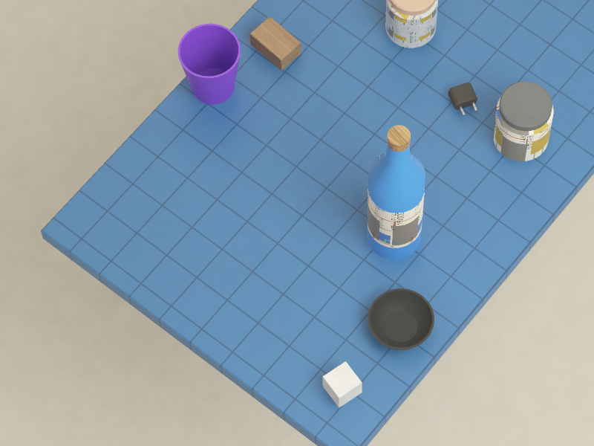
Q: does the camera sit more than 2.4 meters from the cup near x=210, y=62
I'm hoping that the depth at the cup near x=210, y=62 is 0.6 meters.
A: yes
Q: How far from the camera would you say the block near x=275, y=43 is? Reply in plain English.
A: 3.2 meters from the camera.
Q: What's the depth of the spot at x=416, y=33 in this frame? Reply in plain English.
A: Somewhere near 3.1 meters.
